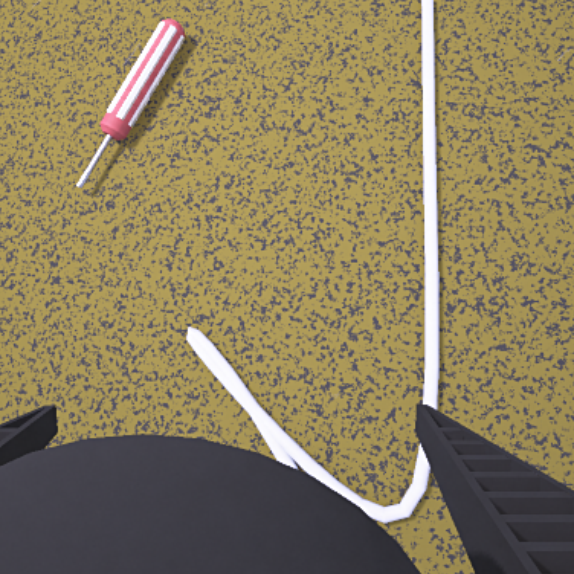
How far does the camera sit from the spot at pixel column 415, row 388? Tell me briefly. 209 millimeters from the camera.
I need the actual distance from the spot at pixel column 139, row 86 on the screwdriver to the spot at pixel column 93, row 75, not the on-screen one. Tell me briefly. 47 millimeters
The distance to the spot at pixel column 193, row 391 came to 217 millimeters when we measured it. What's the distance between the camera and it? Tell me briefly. 217 millimeters, going by the figure you gave.
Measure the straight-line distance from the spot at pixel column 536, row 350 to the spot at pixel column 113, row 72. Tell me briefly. I get 257 millimeters.
